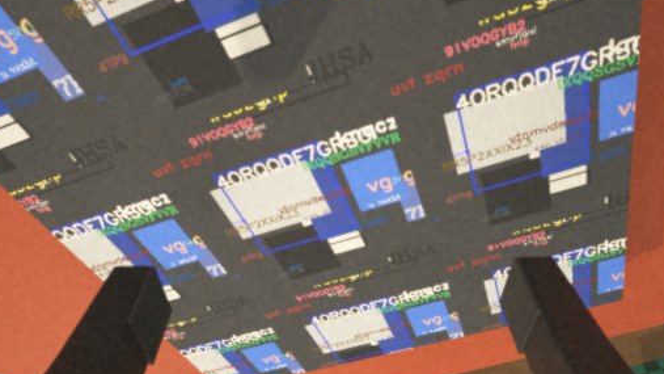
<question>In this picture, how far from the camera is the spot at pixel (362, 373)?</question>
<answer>0.191 m, roughly.</answer>
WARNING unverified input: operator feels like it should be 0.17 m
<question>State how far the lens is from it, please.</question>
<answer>0.191 m, roughly.</answer>
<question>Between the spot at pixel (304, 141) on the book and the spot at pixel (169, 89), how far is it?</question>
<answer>It comes to 0.033 m.</answer>
